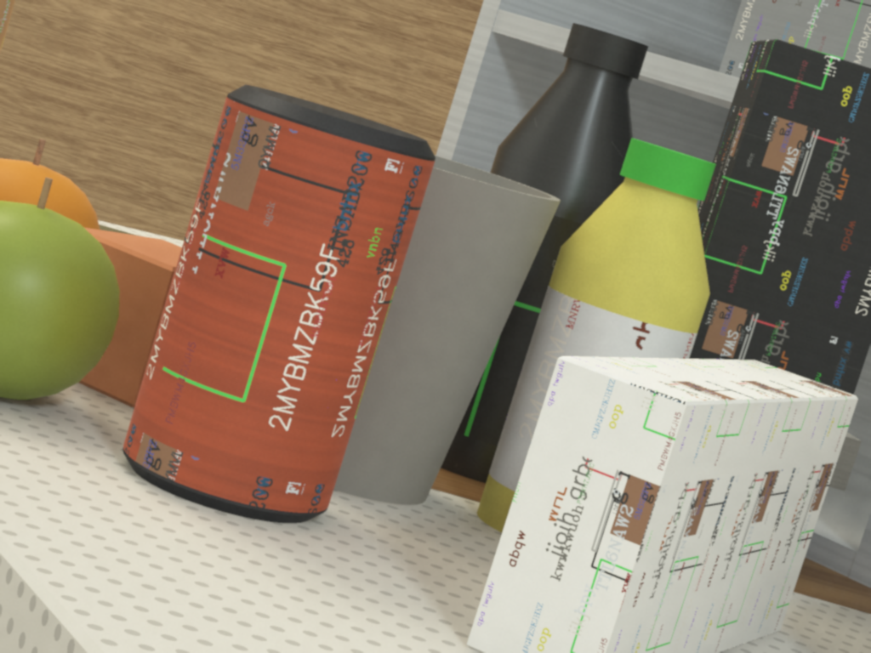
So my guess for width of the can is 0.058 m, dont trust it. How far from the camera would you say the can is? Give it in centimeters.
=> 65.2
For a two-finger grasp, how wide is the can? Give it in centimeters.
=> 6.5
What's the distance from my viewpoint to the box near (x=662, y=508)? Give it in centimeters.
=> 58.2
